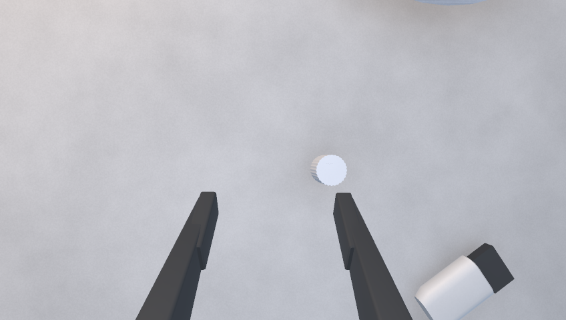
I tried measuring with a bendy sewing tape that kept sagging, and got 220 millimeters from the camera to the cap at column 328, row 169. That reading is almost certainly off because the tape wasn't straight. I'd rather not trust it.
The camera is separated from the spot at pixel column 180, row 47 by 167 millimeters.
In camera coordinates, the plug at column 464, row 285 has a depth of 168 millimeters.
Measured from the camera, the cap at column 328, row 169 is 157 millimeters away.
